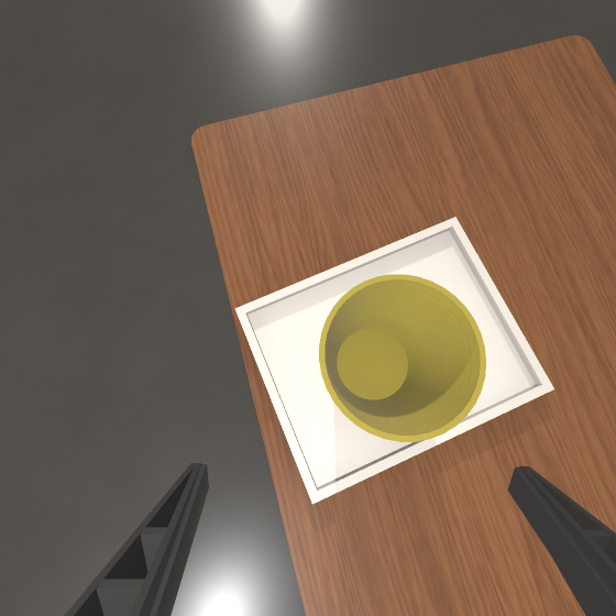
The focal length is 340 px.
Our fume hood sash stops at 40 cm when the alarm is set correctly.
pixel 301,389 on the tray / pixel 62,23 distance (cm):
43
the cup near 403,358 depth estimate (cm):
25.9
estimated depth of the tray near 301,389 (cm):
25.9
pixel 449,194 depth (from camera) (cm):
29.7
